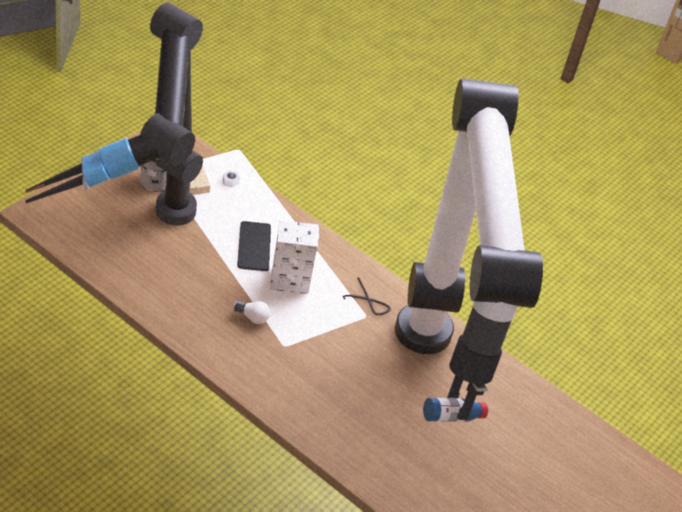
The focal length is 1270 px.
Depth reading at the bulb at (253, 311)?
278 centimeters
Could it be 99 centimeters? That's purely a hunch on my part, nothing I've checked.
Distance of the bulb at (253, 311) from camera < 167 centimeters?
No
